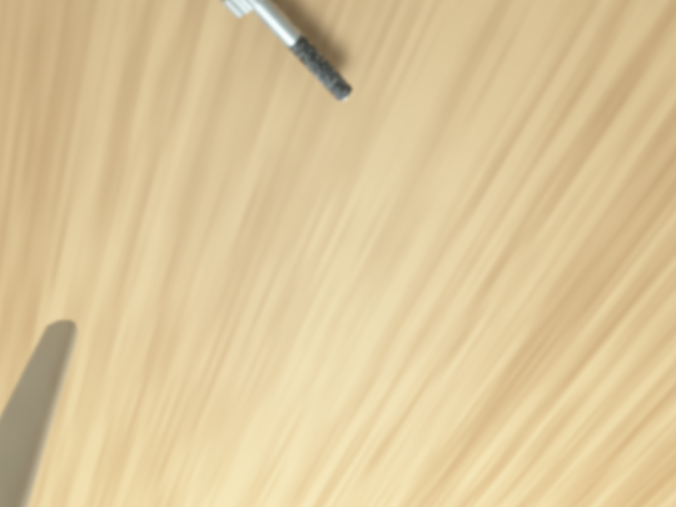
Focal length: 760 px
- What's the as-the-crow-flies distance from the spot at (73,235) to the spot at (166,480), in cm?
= 11.8
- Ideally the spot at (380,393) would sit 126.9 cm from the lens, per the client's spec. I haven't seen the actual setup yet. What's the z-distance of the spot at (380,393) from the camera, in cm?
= 26.4
